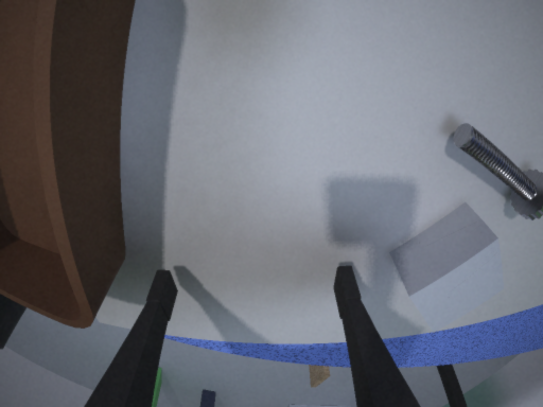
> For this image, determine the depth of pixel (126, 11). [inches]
2.6 inches
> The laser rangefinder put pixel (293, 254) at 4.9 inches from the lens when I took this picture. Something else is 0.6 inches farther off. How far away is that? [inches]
5.5 inches
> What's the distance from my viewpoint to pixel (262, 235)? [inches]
4.7 inches
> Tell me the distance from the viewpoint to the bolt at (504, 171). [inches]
3.2 inches
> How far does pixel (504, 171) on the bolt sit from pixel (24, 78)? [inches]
7.7 inches
